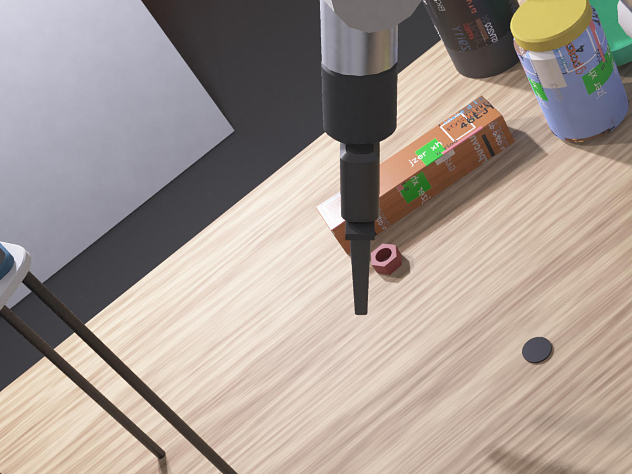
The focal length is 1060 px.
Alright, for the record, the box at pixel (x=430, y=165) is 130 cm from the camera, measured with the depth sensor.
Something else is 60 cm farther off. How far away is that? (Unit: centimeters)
190 cm.
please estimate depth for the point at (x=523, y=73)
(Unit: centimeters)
140.4 cm.
